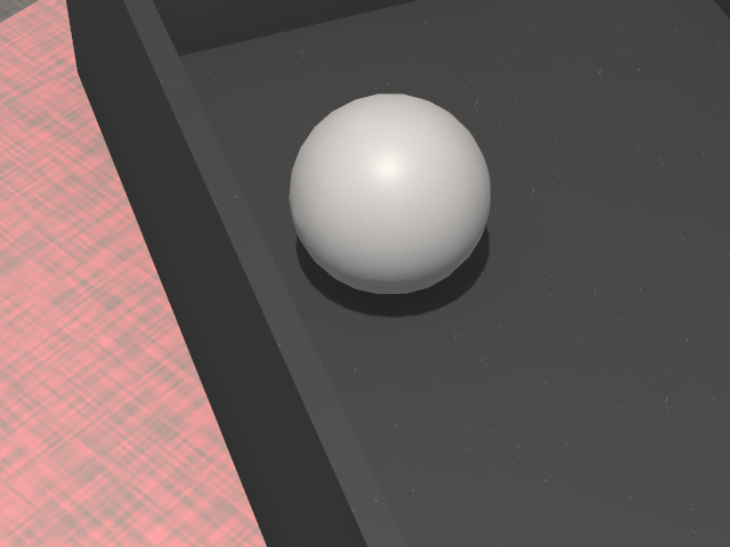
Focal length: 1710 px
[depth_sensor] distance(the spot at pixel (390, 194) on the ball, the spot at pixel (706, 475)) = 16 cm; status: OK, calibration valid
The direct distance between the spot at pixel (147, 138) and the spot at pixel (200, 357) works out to 8.8 cm.
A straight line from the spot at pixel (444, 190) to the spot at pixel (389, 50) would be 17.8 cm long.
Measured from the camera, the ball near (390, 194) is 65.2 cm away.
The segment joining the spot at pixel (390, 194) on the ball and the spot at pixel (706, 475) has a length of 16 cm.
